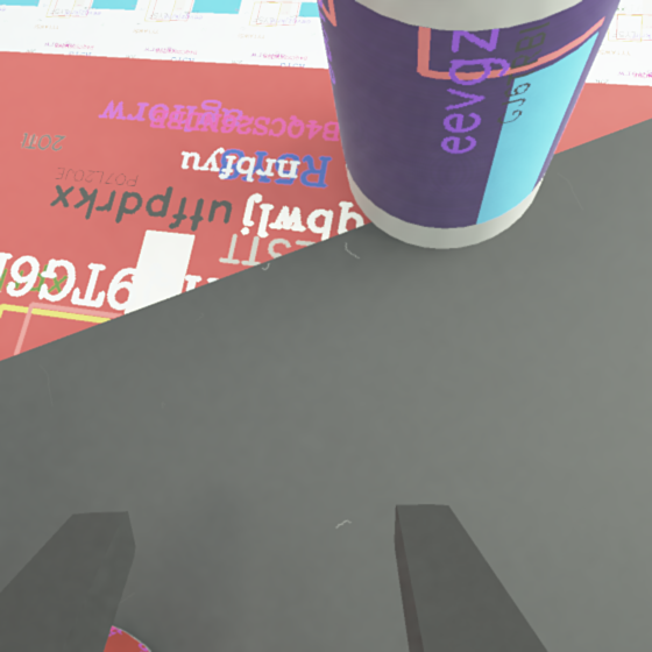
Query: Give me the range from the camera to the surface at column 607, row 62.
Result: 119.9 cm
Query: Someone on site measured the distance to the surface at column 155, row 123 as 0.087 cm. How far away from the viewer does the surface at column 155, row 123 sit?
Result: It looks closer to 22 cm, so I'd double-check that 0.087 cm.
